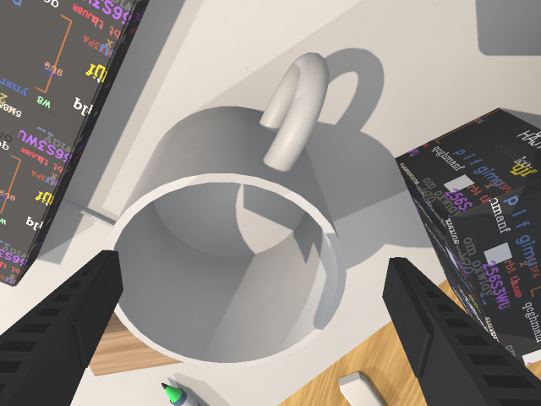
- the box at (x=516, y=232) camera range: 163 millimeters.
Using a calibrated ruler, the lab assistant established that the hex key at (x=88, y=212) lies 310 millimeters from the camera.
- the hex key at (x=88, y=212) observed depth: 310 millimeters.
